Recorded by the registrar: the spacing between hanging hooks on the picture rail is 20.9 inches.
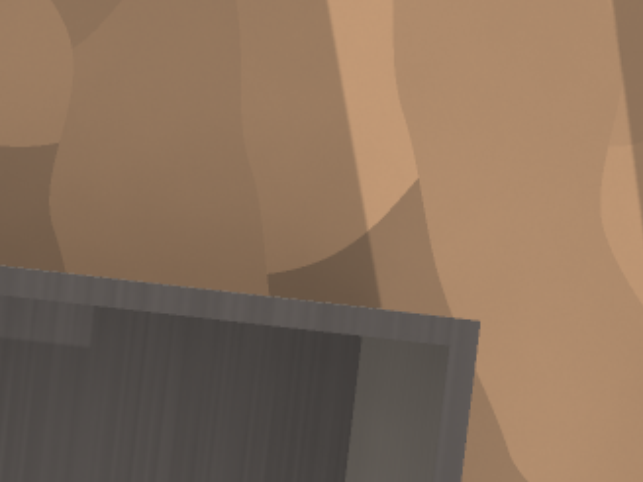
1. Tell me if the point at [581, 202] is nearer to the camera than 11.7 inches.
Yep.
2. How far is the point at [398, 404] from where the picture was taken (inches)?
7.4
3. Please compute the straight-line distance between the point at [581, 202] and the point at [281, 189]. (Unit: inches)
2.3
